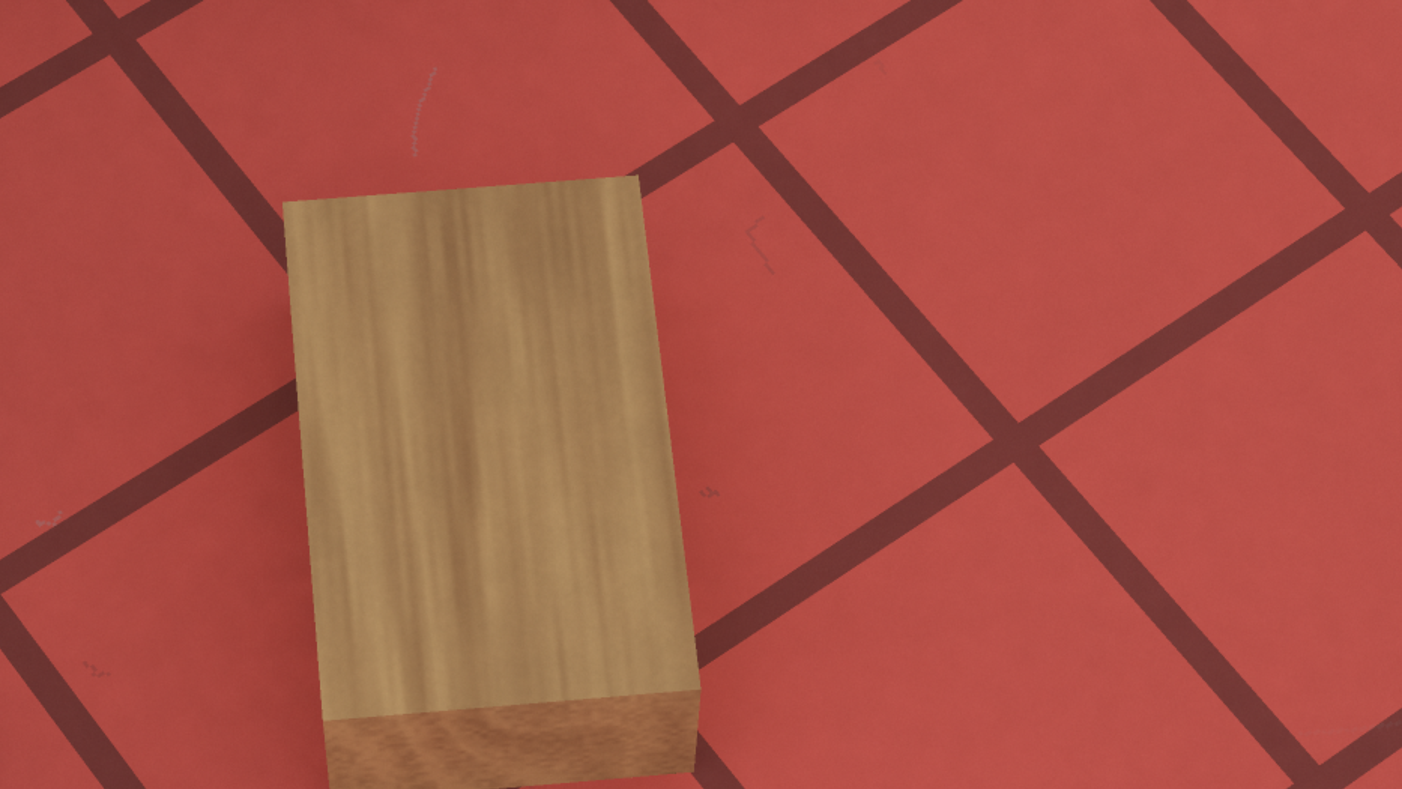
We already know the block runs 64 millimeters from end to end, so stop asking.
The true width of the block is 38 millimeters.
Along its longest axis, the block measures 64 millimeters.
